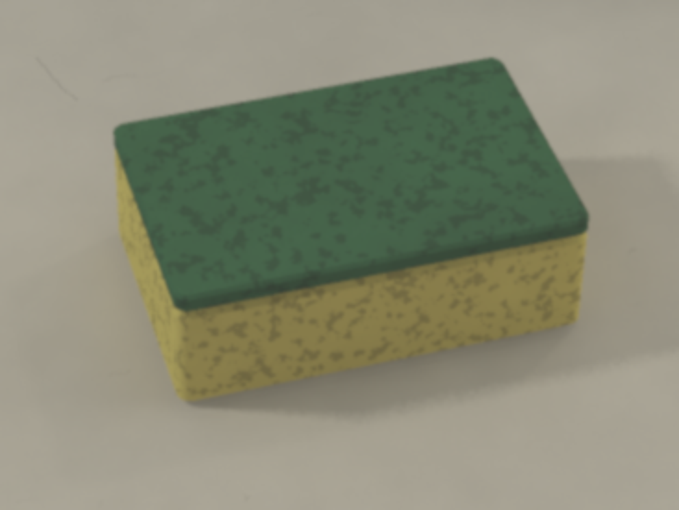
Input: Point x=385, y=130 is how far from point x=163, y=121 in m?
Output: 0.061
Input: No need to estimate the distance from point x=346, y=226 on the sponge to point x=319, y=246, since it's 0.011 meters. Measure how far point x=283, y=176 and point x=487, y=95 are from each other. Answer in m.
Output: 0.067
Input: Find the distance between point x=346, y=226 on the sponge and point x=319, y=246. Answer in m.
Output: 0.011
